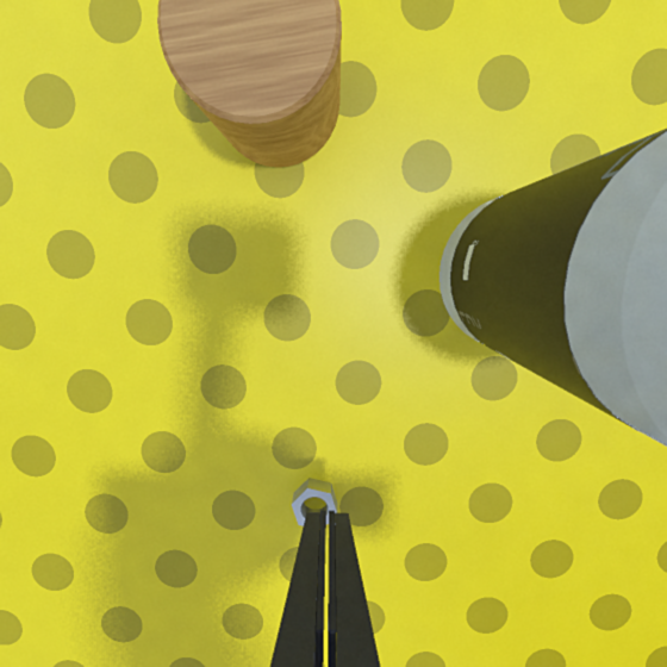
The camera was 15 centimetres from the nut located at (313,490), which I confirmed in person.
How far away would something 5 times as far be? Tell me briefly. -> That comes to 75 centimetres.
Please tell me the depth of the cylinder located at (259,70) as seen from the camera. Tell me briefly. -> In camera coordinates, the cylinder located at (259,70) has a depth of 9.2 centimetres.
